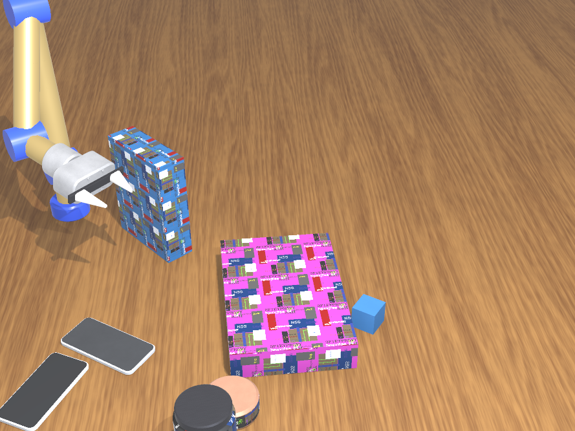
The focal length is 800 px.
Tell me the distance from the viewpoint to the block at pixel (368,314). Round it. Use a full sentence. The range from the camera to the block at pixel (368,314) is 132cm.
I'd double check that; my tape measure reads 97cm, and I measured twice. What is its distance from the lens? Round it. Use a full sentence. Measured from the camera, the block at pixel (368,314) is 97cm away.
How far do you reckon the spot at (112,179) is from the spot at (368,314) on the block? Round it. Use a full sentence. A string stretched from the spot at (368,314) on the block to the spot at (112,179) would measure 36cm.
